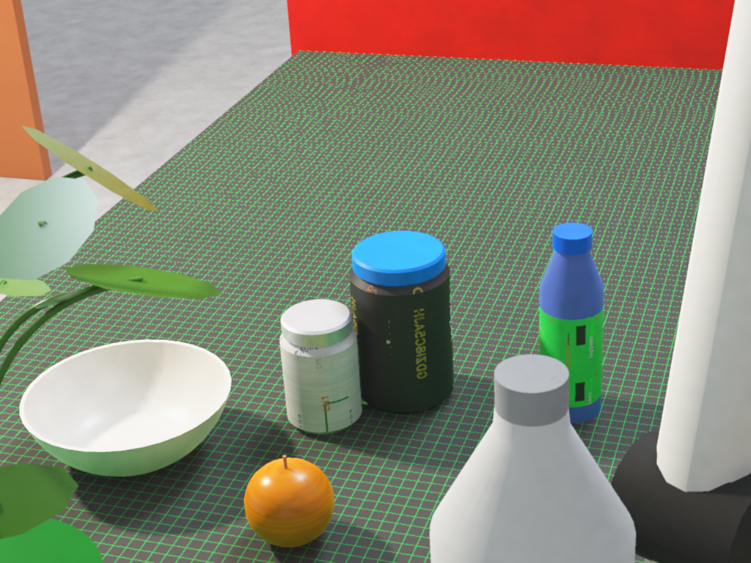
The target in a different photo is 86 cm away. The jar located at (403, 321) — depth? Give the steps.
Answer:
Real size: about 14.8 cm
Opposite edges: (397, 231), (405, 413)
Size in pixels = sqrt((405 - 397)^2 + (413 - 231)^2) = 182 px
Focal length: about 1330 px
Depth = focal length * real size / size in pixels = 1330 * 14.8 / 182 = 108.2 cm
